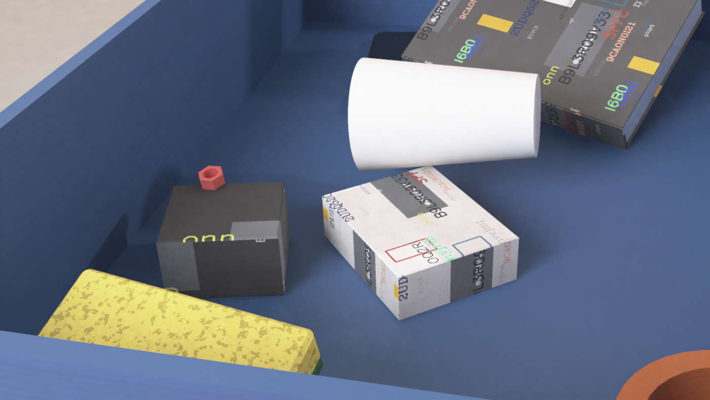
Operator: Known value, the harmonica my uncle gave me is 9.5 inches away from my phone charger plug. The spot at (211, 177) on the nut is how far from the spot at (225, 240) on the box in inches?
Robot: 2.1 inches
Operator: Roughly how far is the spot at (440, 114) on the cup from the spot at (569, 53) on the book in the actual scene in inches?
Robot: 6.6 inches
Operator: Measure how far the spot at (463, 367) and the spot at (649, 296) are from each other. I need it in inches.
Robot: 4.4 inches
